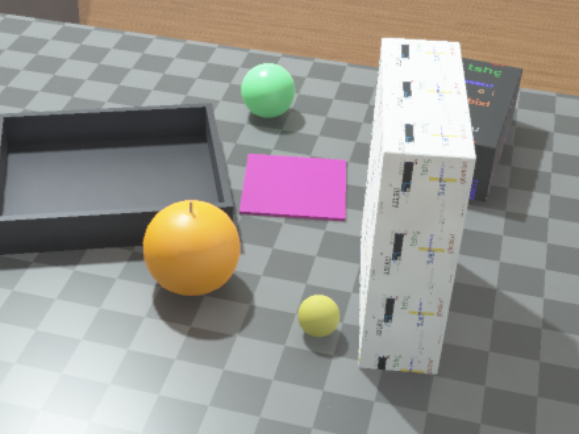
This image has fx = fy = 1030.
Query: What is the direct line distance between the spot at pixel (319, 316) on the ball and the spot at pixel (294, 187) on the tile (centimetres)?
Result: 21.1
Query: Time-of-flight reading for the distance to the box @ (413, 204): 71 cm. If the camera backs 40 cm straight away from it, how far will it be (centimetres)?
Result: 111
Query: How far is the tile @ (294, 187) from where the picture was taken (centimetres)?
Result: 99.2
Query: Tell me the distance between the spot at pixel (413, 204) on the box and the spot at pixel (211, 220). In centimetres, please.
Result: 19.1
